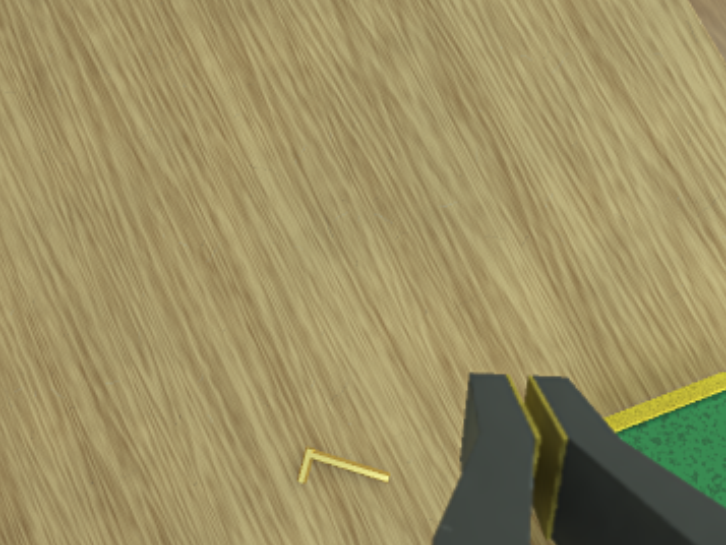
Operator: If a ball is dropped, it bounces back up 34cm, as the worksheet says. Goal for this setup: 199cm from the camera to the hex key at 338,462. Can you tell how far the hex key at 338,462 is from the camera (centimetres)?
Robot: approx. 29.2 cm
